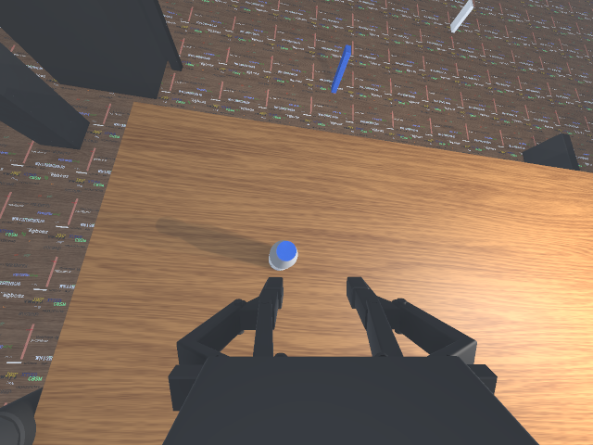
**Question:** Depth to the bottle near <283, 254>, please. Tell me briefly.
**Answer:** The depth of the bottle near <283, 254> is 32.3 cm.

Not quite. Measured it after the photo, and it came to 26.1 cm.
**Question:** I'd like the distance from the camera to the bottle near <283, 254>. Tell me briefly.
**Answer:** The distance from the camera to the bottle near <283, 254> is 26.1 cm.

